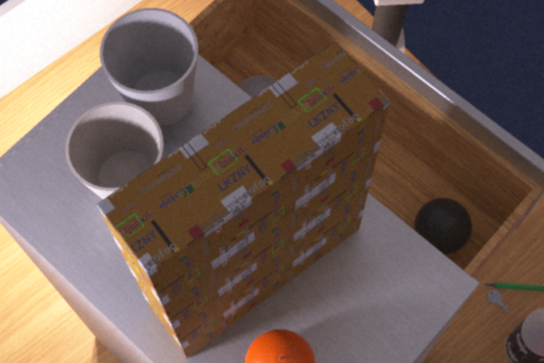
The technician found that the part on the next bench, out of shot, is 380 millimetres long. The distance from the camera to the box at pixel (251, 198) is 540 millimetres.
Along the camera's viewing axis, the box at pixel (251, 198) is 540 millimetres out.
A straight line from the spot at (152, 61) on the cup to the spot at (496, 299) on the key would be 741 millimetres long.
